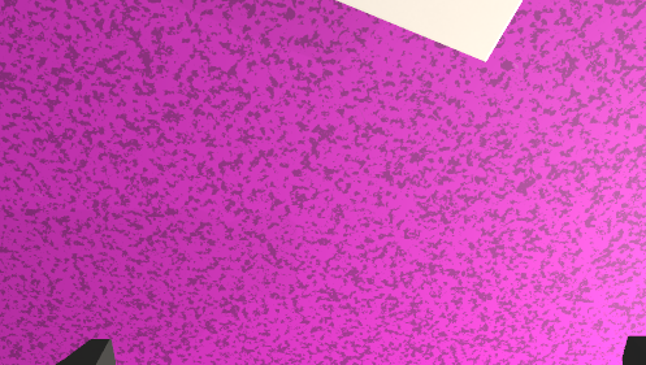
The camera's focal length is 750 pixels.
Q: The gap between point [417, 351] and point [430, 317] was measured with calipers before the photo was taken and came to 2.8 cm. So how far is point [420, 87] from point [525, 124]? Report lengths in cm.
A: approx. 5.7 centimeters
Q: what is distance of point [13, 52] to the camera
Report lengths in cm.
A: approx. 34.4 centimeters
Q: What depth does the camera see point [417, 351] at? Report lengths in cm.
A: approx. 45.4 centimeters
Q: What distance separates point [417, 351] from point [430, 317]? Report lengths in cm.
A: 2.8 centimeters
